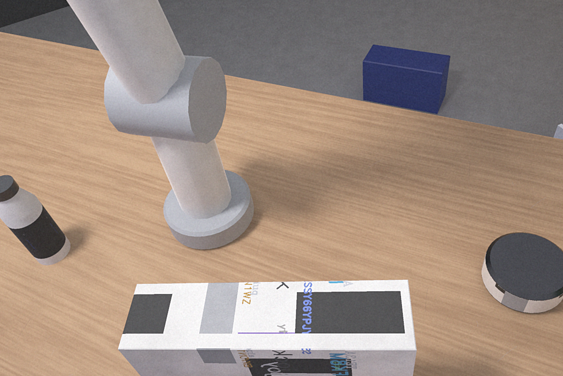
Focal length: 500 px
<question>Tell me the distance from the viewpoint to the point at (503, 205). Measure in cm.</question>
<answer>62.7 cm</answer>
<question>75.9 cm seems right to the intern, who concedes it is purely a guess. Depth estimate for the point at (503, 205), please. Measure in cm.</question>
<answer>62.7 cm</answer>
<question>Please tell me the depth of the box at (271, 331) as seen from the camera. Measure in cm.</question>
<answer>37.8 cm</answer>
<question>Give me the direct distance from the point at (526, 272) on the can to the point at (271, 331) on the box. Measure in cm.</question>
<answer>29.9 cm</answer>
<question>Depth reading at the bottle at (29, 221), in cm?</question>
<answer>60 cm</answer>
